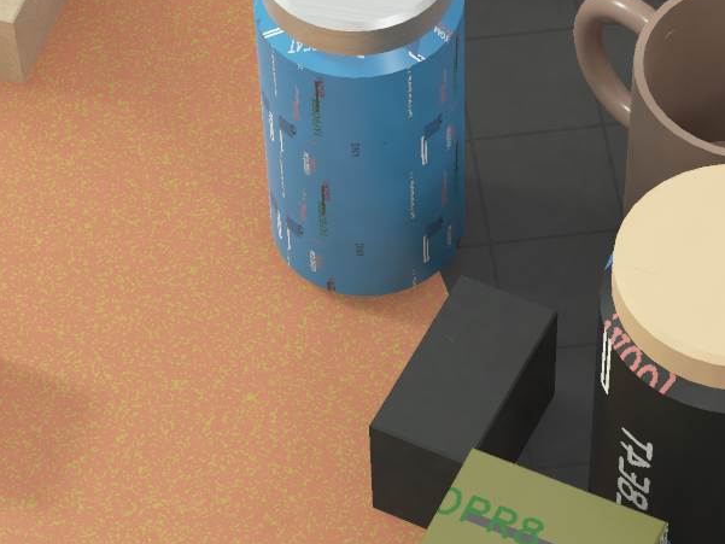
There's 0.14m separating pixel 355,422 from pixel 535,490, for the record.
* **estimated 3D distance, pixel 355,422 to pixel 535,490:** 0.14m
